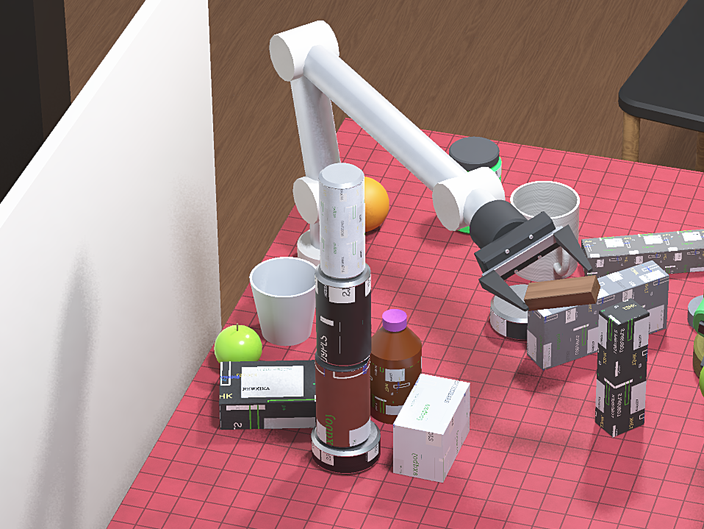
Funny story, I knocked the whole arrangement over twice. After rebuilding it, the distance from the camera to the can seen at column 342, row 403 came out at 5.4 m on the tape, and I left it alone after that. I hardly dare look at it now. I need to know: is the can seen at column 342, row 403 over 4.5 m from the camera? Yes
